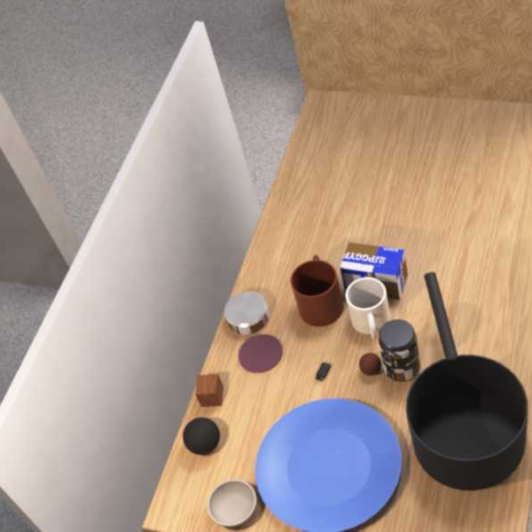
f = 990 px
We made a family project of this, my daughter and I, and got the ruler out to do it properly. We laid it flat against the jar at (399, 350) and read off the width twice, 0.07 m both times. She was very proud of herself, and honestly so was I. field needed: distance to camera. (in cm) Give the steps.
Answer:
True size = 7.0 cm (from the question)
Edges: (381, 353), (418, 347)
Size in pixels = sqrt((418 - 381)^2 + (353 - 347)^2) = 37 px
Depth = focal length * true size / size in pixels = 990 * 7.0 / 37 = 187.3 cm
